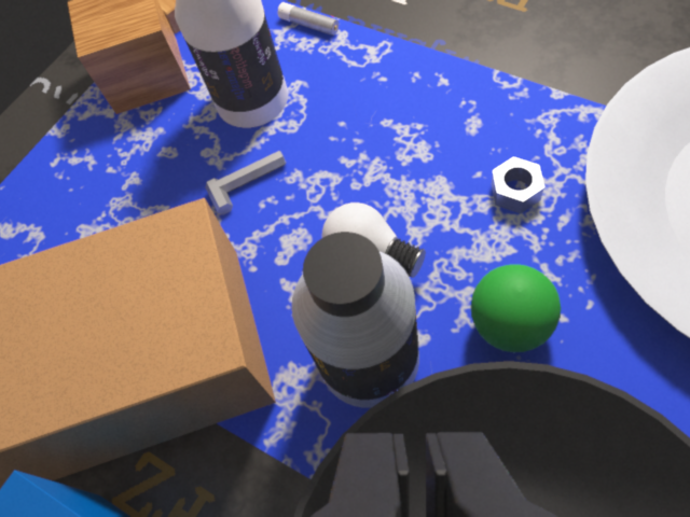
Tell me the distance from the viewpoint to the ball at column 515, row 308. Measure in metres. 0.291
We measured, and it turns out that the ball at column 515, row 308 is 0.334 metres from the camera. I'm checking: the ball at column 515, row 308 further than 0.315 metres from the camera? yes
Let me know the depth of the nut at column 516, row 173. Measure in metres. 0.418
